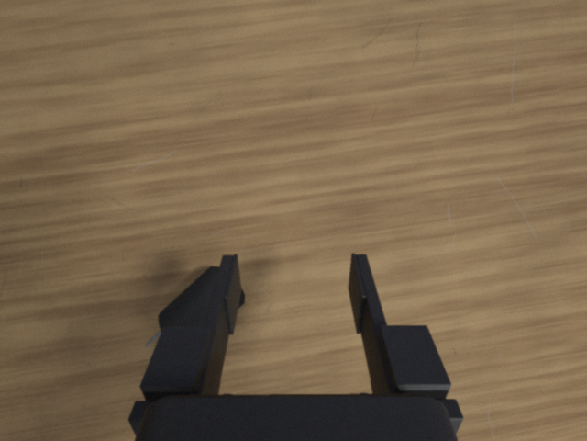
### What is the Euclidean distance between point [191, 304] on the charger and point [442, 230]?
16.7 cm

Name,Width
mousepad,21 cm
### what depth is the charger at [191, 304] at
20.2 cm

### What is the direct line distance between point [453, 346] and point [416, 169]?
12.7 cm

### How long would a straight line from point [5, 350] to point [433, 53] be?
33.1 cm

